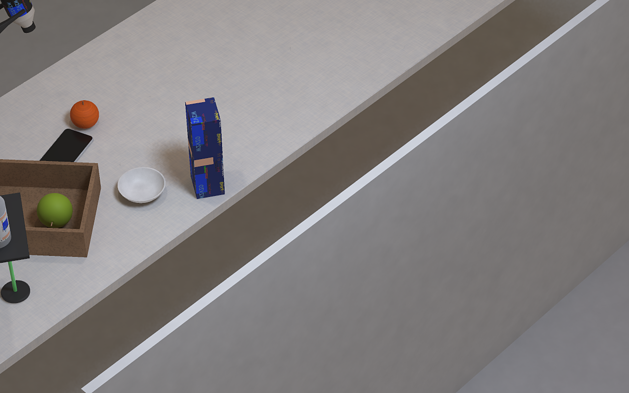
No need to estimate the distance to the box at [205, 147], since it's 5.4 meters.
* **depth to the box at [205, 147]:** 5.4 meters.
